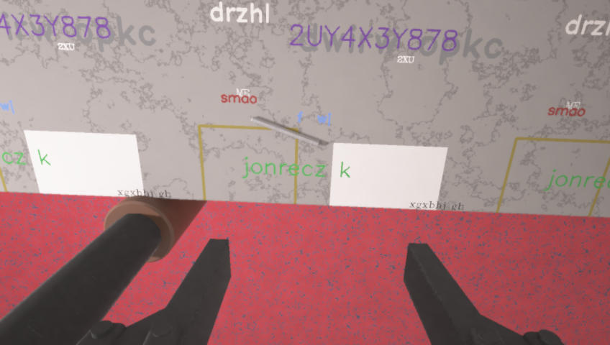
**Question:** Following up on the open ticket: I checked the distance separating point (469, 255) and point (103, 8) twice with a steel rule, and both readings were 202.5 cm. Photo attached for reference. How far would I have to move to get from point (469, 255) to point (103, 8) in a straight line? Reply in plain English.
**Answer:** No need to estimate: it's 202.5 cm.

